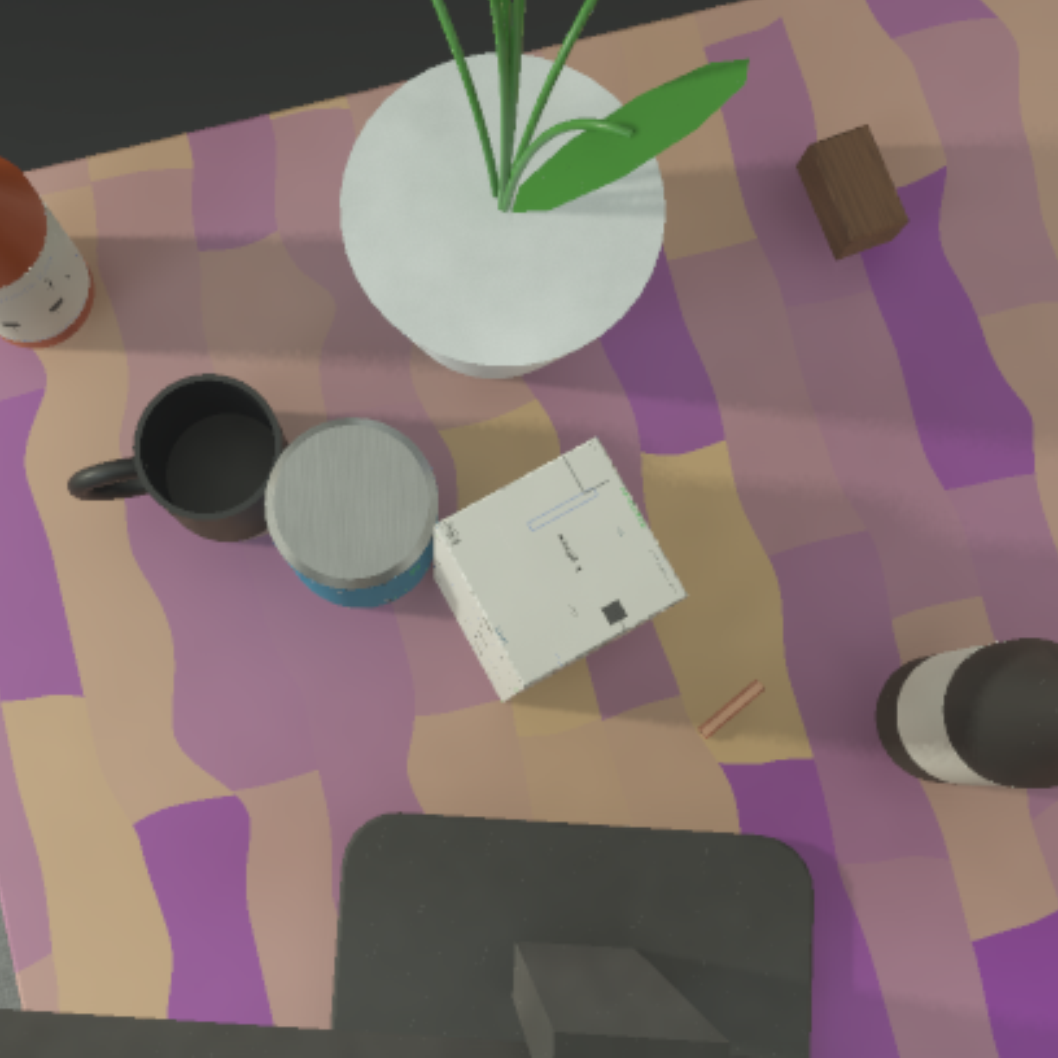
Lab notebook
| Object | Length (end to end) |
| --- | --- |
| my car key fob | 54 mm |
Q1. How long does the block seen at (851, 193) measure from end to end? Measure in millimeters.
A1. 56

